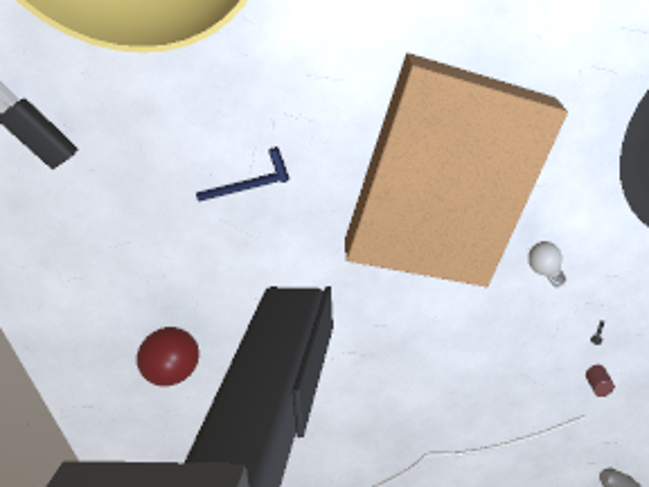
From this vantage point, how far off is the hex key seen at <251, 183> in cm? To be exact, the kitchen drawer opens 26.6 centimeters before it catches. 41.9
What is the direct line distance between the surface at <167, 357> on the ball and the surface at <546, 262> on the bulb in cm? 26.5
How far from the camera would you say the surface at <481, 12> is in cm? 36.4
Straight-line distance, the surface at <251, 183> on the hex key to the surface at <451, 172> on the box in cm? 12.7
